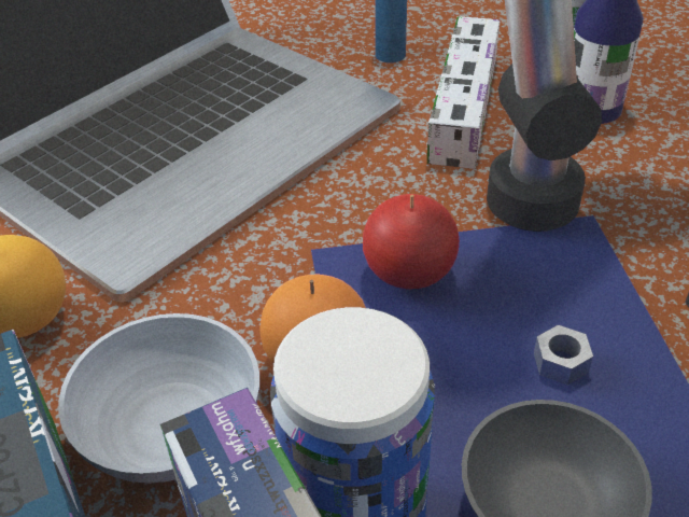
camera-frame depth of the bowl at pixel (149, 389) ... 547 mm.
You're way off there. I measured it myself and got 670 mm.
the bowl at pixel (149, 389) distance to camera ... 670 mm.
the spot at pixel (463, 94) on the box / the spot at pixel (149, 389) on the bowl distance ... 446 mm.
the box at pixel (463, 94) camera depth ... 883 mm.
